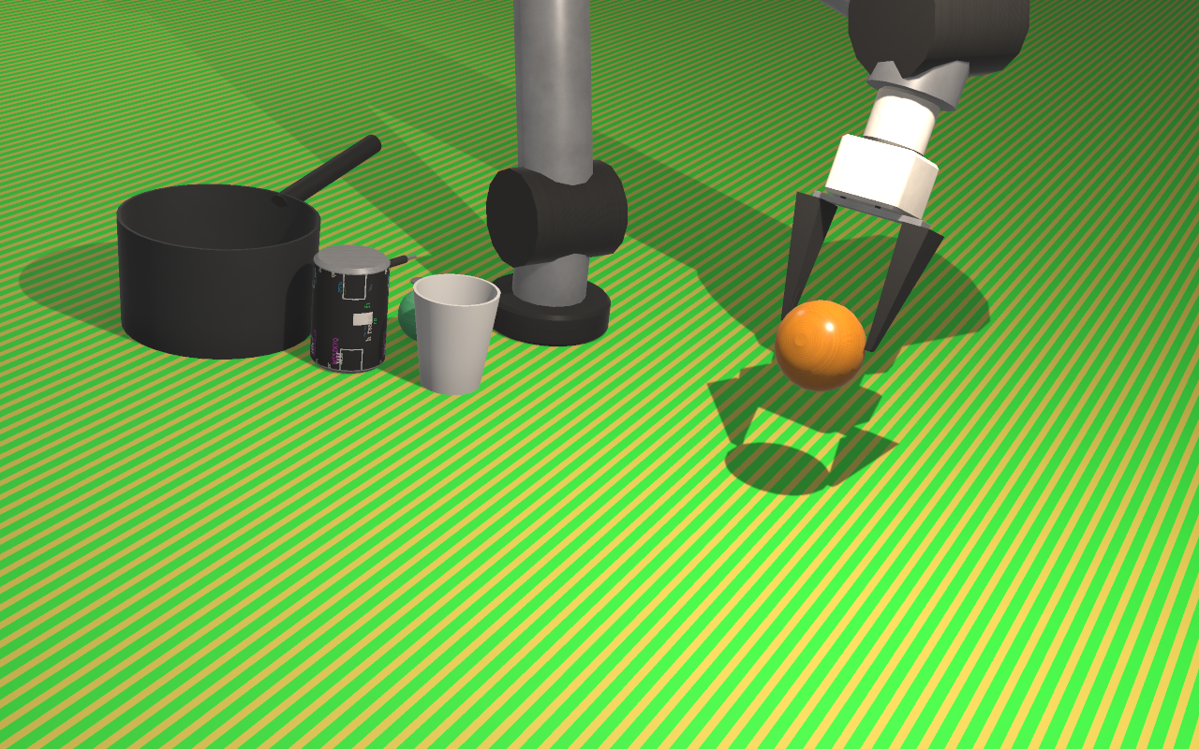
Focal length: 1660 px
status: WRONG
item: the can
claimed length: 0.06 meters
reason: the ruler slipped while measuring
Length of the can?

0.13 meters

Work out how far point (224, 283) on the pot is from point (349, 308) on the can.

0.12 meters

